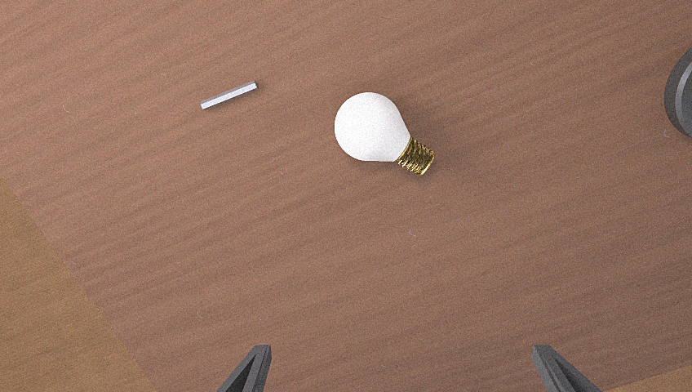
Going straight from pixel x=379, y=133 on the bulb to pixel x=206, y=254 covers 8.7 in.
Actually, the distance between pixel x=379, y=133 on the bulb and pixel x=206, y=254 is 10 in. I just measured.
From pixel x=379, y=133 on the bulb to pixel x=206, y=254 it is 10 in.
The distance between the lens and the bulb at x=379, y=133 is 17.8 in.
